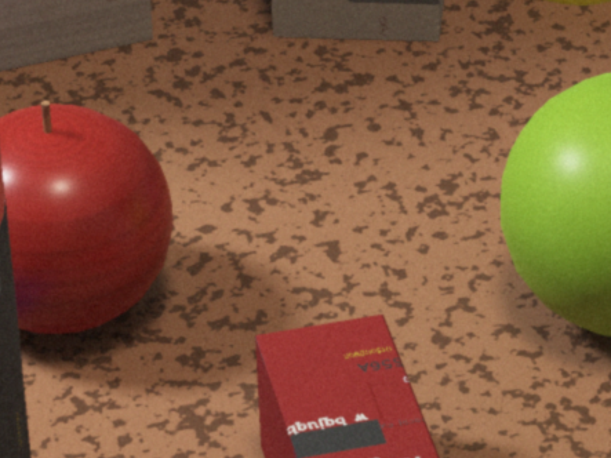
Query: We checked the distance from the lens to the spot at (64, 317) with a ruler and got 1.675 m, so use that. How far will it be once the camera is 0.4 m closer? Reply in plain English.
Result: It works out to 1.275 m.
